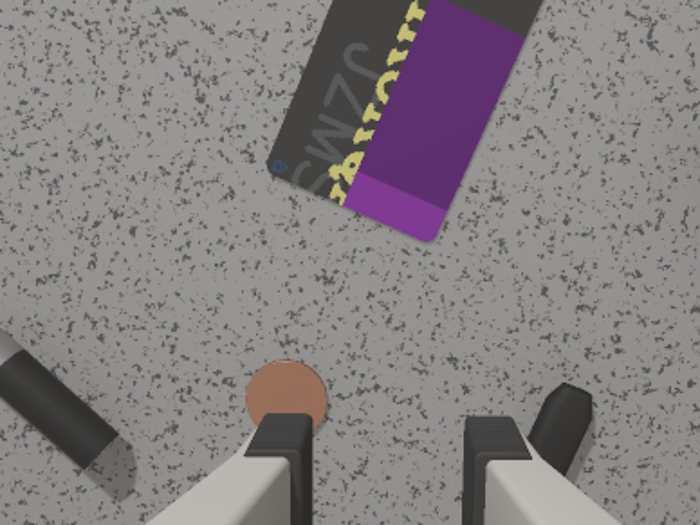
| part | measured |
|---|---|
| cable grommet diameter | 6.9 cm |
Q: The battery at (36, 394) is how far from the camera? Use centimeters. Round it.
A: The z-distance from the camera to the battery at (36, 394) is 22 cm.
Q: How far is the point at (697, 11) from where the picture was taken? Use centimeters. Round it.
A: The distance between the lens and the point at (697, 11) is 21 cm.
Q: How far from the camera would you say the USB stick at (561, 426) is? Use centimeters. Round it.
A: Seen from the camera, the USB stick at (561, 426) lies at a depth of 22 cm.
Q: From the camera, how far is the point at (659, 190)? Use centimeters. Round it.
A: Relative to the camera, the point at (659, 190) sits at a depth of 21 cm.
